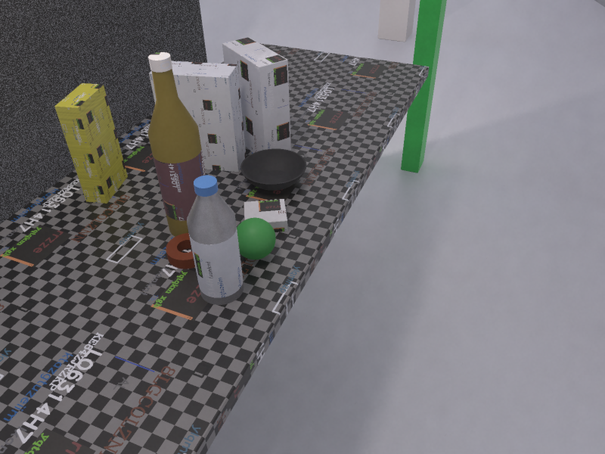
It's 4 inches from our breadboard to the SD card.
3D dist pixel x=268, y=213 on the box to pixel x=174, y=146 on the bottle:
8.1 inches
